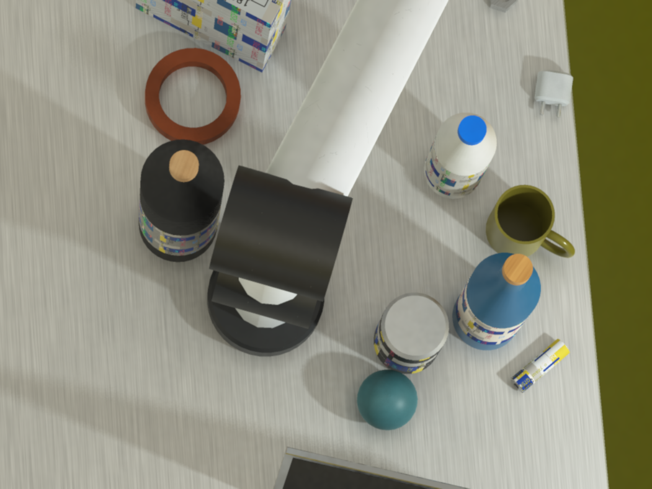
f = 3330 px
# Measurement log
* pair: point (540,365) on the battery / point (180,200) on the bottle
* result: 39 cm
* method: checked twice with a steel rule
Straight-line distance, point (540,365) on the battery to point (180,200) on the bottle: 39 cm.
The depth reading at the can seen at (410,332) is 287 cm.
